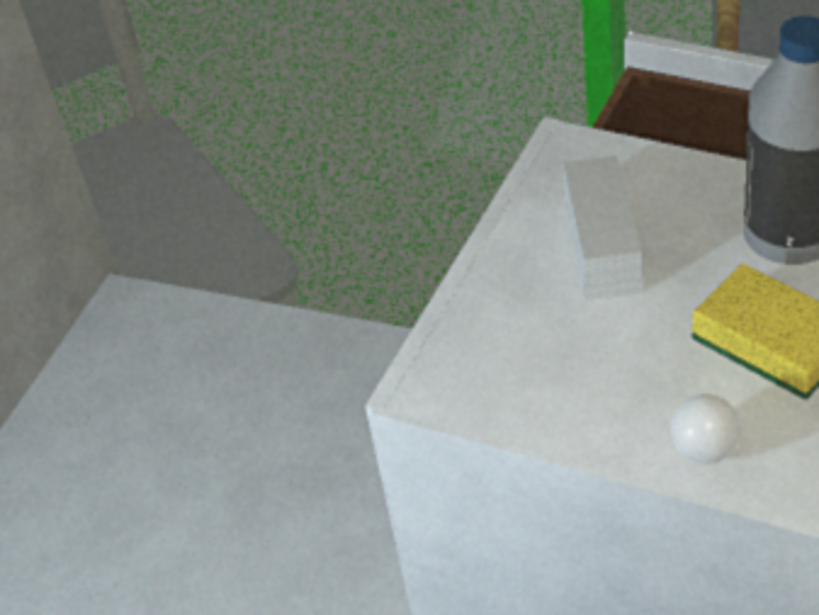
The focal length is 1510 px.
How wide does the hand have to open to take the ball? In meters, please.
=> 0.038
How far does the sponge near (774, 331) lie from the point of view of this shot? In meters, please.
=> 0.905
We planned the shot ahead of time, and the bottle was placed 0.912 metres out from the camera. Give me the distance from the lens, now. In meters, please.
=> 0.912
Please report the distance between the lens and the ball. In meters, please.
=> 0.842
